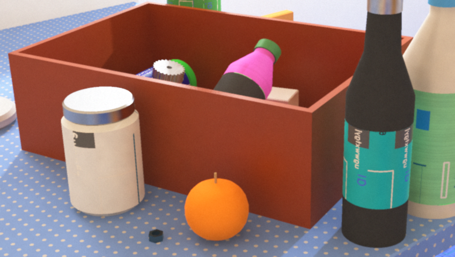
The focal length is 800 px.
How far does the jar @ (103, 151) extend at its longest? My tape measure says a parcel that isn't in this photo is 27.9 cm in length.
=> 12.9 cm.
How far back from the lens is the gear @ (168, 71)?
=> 97.9 cm.
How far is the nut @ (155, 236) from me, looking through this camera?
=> 74.6 cm.
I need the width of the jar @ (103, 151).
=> 7.4 cm.
